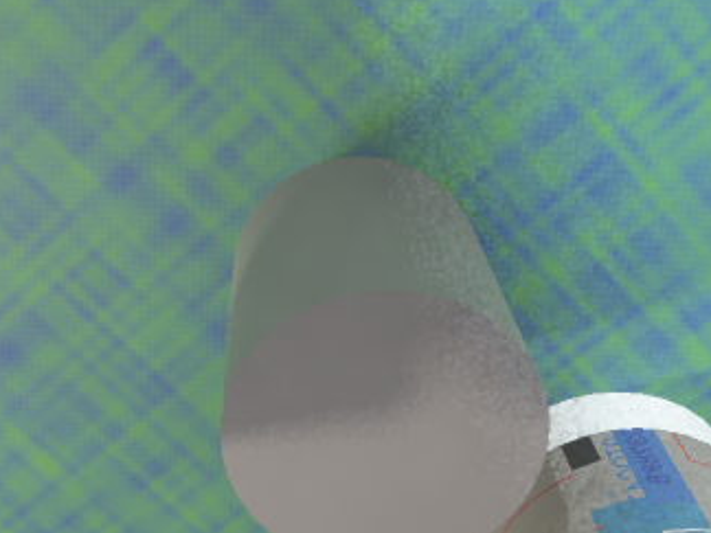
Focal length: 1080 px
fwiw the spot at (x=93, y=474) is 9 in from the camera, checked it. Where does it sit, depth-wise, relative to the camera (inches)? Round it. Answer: 9
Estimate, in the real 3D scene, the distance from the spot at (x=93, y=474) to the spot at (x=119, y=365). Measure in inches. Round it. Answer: 1
